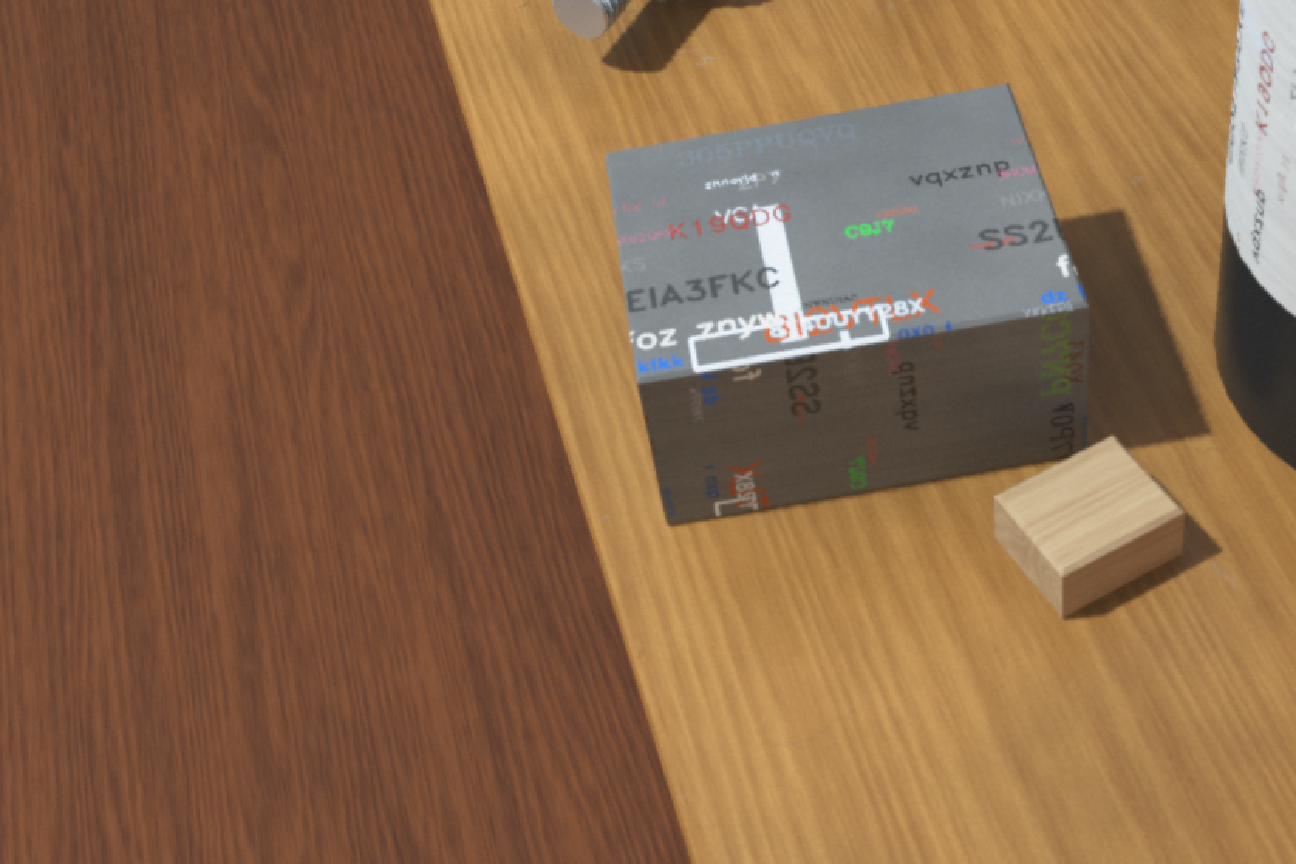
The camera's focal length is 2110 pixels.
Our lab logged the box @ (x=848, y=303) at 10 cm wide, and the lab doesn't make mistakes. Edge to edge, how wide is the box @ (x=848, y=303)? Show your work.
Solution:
Actual size ≈ 10.0 cm (your figure)
There's nothing to calculate: the width is 10.0 cm.
